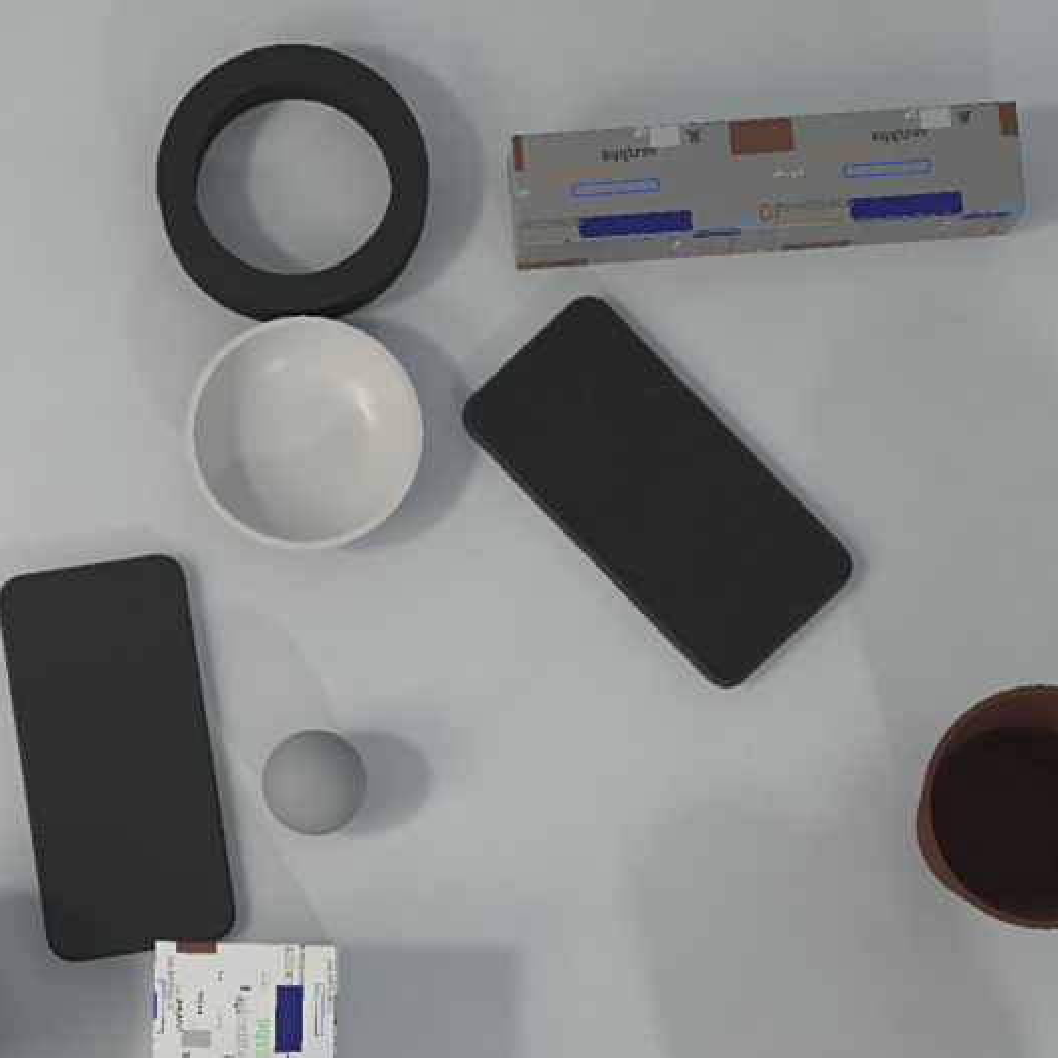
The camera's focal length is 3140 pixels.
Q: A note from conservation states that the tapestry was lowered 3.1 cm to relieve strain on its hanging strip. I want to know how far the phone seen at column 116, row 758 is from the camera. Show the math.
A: True size ~ 14.8 cm
Endpoints: (86, 567), (145, 950)
Size in the image = sqrt((145 - 86)**2 + (950 - 567)**2) = 388 px
Depth = focal length * true size / size in the image = 3140 * 14.8 / 388 = 119.8 cm
